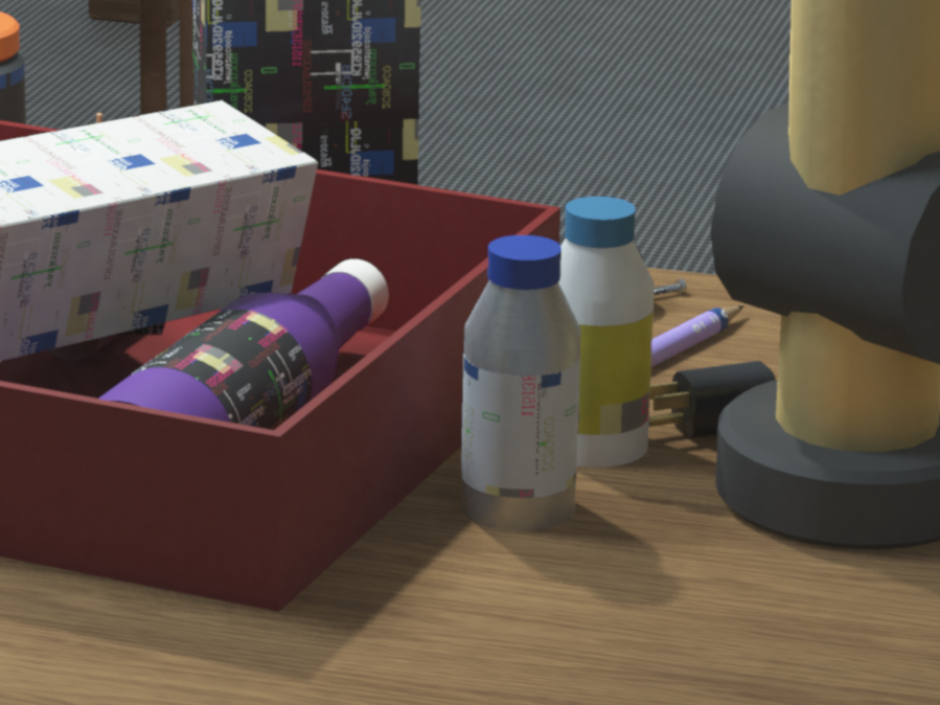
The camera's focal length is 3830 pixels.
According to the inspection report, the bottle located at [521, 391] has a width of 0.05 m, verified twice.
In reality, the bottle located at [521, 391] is 0.05 m wide.
